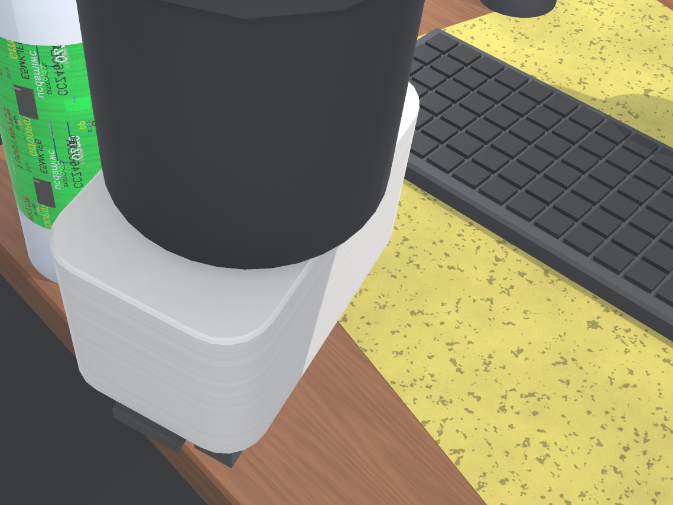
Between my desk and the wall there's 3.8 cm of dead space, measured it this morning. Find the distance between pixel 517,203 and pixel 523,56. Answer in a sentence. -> My estimate is 17.4 cm.
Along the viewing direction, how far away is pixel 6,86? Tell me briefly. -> 44 cm or so.
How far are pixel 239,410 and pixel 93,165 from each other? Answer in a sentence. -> The distance is about 25.1 cm.
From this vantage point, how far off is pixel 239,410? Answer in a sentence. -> That's 24.6 cm.
